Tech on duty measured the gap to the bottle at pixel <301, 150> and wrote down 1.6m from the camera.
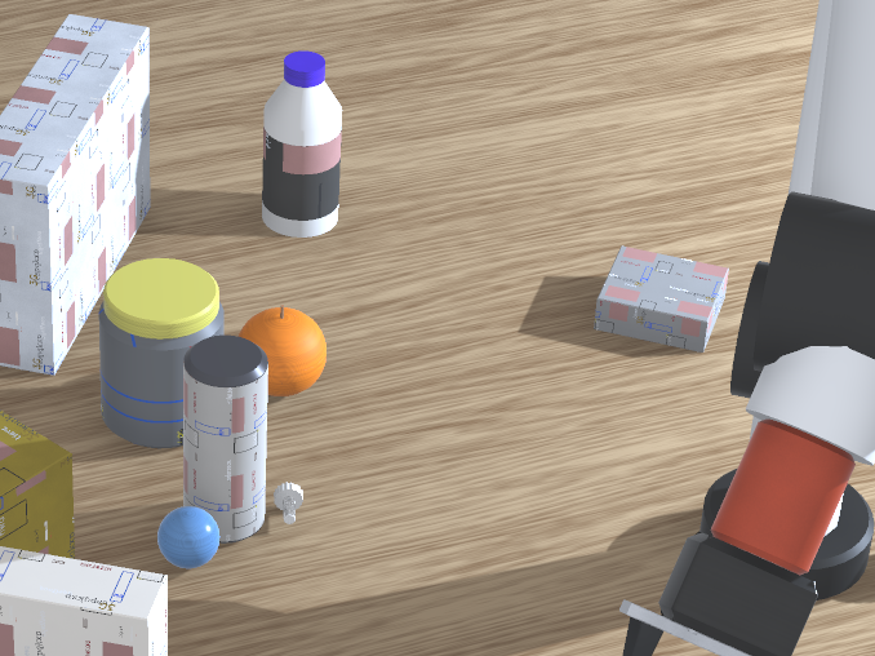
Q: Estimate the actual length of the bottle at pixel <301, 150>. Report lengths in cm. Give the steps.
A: Distance from the camera: about 160.0 cm (from the question)
Edges: (300, 237), (304, 51)
Size in pixels = sqrt((304 - 300)^2 + (237 - 51)^2) = 186 px
Focal length: about 2910 px
Physical size = distance from the camera * size in pixels / focal length = 160.0 * 186 / 2910 = 10.2 cm
